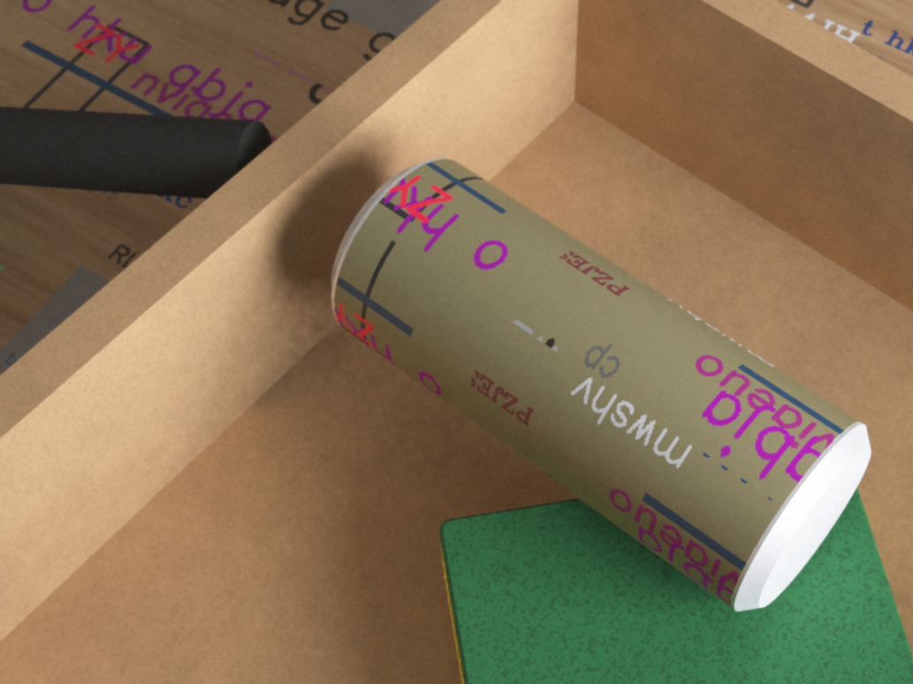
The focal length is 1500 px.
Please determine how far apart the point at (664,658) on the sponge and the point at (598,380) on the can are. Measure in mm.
71 mm.
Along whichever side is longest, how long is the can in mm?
138 mm.
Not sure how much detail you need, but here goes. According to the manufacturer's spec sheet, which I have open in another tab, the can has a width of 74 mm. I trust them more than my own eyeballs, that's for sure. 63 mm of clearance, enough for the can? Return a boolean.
False
